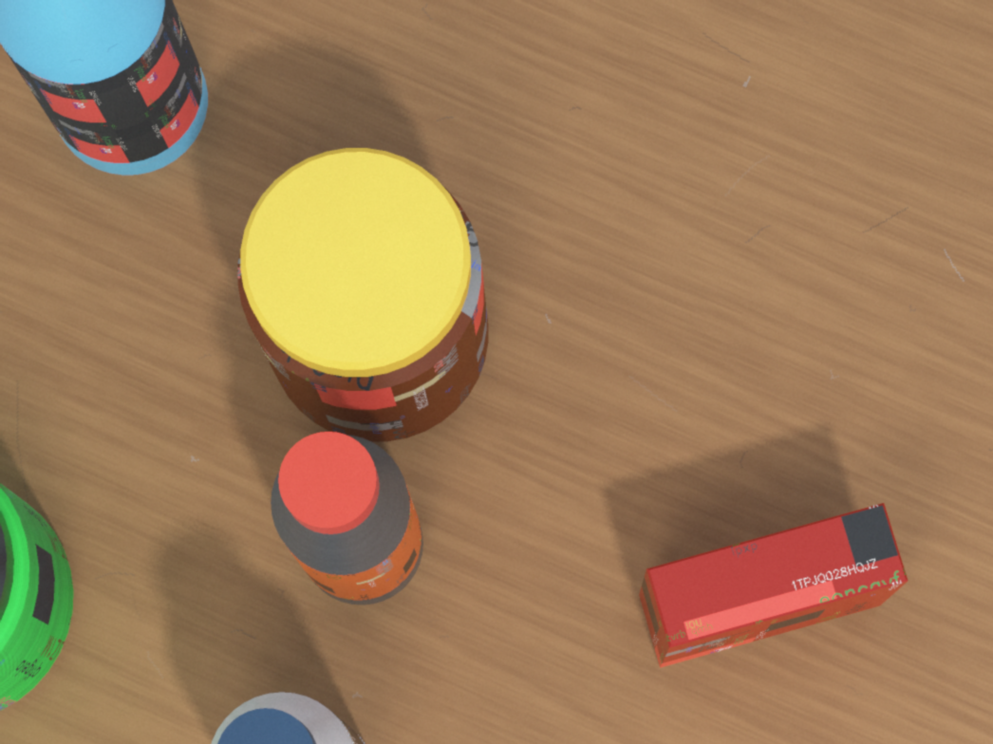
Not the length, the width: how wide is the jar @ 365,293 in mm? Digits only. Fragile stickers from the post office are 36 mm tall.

79

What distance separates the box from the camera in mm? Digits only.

797

